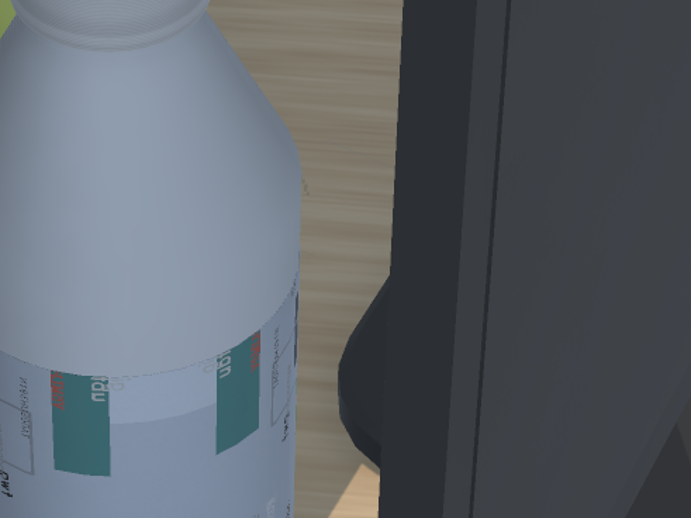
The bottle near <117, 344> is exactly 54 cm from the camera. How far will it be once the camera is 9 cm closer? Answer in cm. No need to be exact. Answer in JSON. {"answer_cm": 45}
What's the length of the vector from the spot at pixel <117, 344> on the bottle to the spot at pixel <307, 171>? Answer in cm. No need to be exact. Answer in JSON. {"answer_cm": 19}
